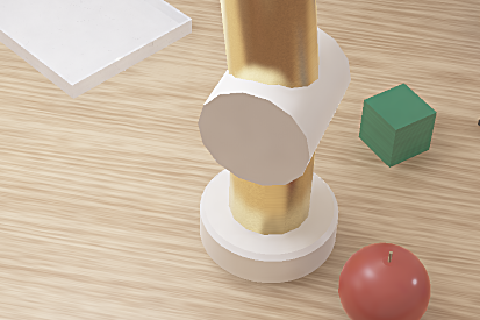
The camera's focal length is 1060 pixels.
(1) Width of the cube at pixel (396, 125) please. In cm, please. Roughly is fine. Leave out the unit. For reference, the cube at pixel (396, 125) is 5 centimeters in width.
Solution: 5
